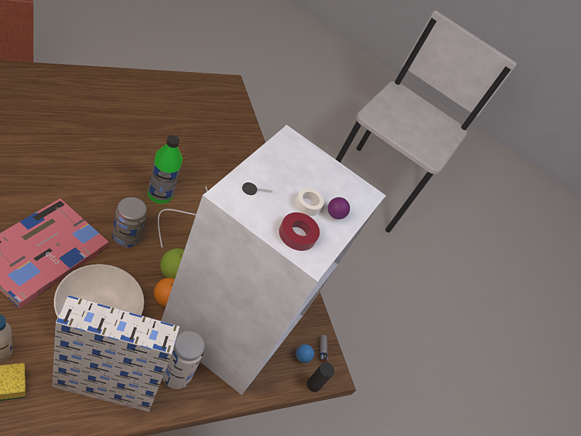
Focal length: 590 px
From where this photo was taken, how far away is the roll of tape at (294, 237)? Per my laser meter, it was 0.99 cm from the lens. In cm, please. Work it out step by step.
0.99 cm can't be right, so I'll go by the picture.
Real span ~ 6.5 cm
Edges: (281, 222), (316, 240)
Apparent span = sqrt((316 - 281)**2 + (240 - 222)**2) = 39 px
Distance from the camera = focal length * real span / apparent span = 590 * 6.5 / 39 = 98.3 cm
